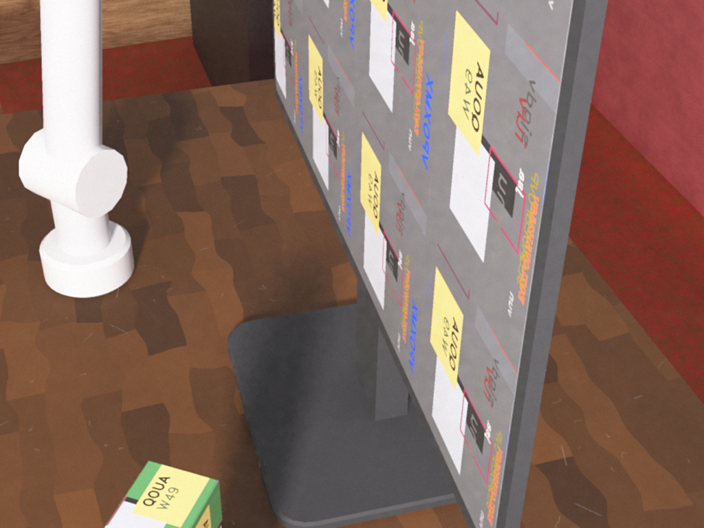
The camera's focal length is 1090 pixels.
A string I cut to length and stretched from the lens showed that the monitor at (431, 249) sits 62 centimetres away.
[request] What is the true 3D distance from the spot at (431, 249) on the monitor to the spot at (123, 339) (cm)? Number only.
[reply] 43.3
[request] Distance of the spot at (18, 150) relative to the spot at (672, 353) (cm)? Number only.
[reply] 157.5
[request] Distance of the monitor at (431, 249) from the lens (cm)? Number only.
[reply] 62
